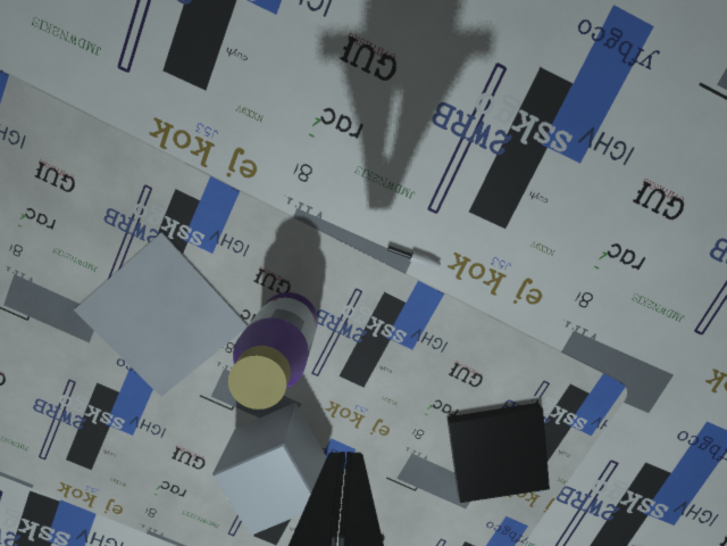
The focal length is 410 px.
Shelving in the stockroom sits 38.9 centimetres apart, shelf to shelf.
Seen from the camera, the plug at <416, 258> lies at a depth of 29.2 centimetres.
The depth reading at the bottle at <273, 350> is 21.9 centimetres.
